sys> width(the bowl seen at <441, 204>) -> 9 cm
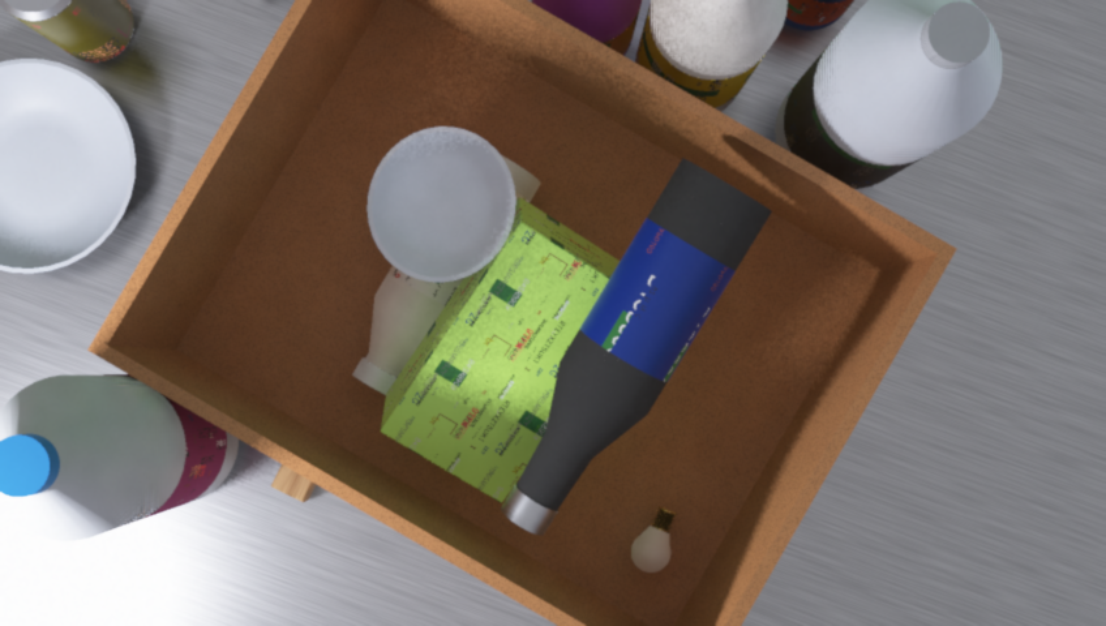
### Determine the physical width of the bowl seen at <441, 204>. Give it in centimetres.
9 cm

